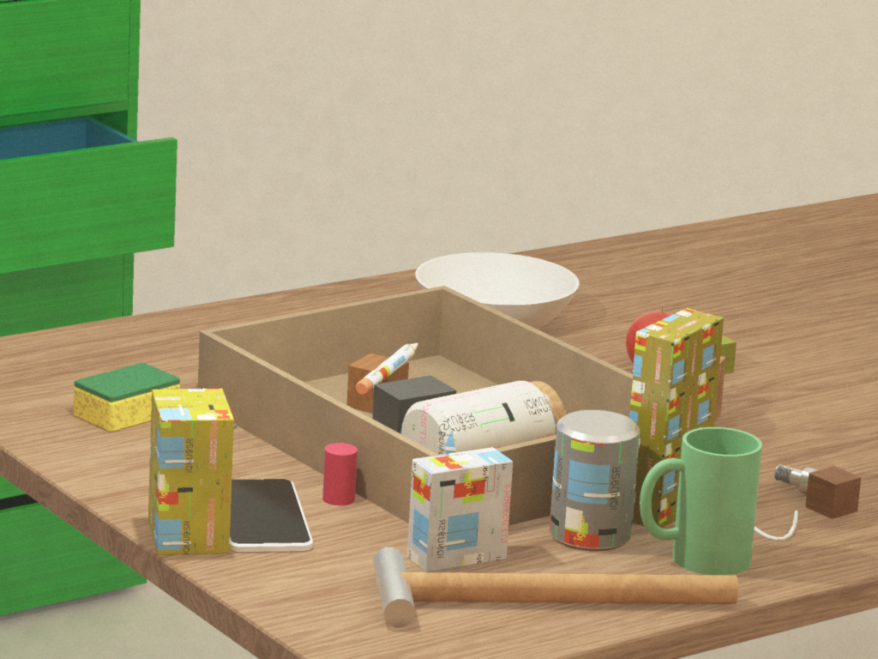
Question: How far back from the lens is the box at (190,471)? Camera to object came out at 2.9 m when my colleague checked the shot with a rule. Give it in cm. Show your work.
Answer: Distance from the camera = 290.0 cm (given)
Answer: 290.0 cm
